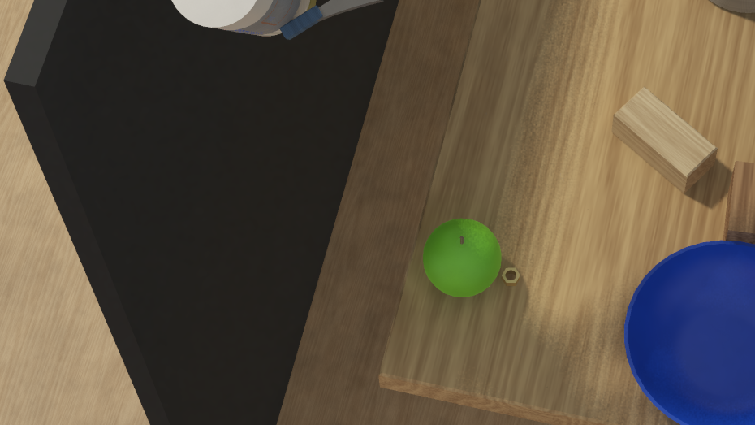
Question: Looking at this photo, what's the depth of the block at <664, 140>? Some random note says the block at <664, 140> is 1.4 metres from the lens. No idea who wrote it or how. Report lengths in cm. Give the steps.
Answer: True size ≈ 8.6 cm
Endpoints: (623, 105), (704, 174)
Size in the image = √((704 - 623)² + (174 - 105)²) = 106 px
Focal length ≈ 2100 px
Depth = focal length × true size / size in the image = 2100 × 8.6 / 106 = 170.4 cm
